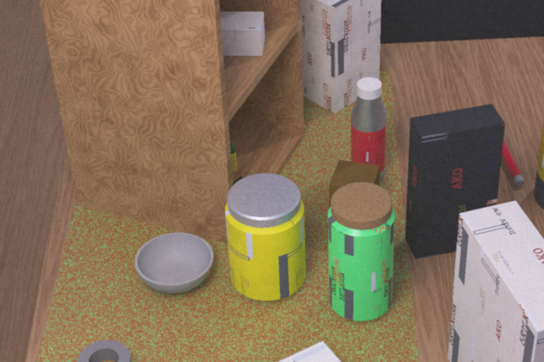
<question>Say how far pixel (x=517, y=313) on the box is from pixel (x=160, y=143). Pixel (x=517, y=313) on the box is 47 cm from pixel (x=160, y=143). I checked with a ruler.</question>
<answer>According to the information above, 47 cm.</answer>
